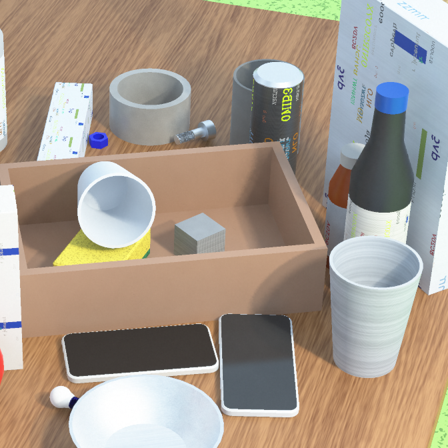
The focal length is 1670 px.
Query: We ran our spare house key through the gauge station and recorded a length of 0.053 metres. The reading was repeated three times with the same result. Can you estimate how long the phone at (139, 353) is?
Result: 0.14 metres
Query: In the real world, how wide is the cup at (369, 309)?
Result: 0.07 metres
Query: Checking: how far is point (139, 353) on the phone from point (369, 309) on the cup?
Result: 0.22 metres
